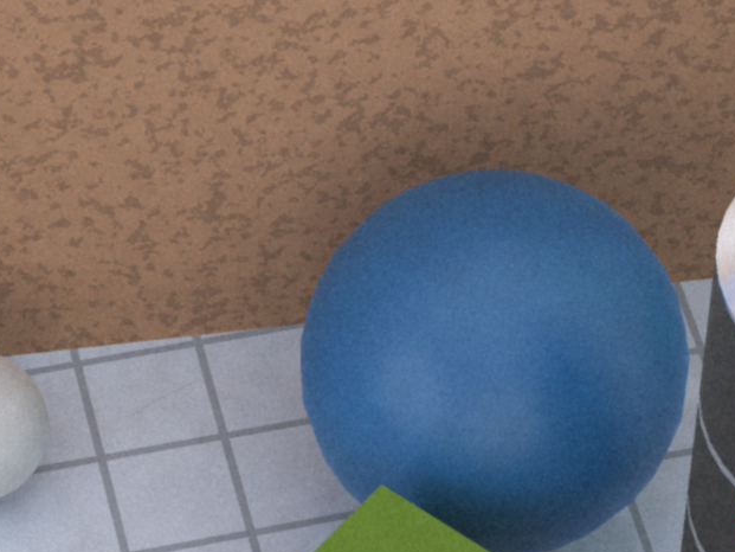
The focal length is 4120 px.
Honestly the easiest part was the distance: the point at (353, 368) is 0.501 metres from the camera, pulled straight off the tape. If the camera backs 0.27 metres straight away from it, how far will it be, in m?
That comes to 0.771 metres.

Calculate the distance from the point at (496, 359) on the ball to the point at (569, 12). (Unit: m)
I get 0.05 metres.

